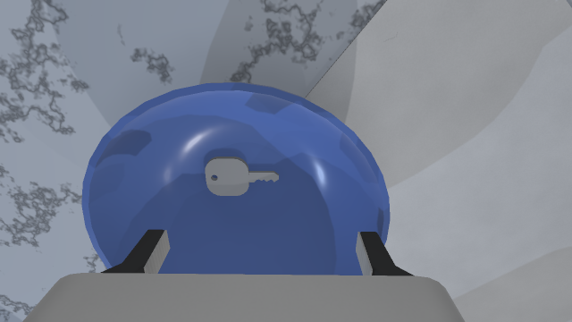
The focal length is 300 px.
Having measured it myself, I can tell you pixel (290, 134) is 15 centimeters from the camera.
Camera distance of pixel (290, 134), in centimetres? 15 cm.
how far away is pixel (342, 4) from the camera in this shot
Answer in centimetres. 13.3 cm.
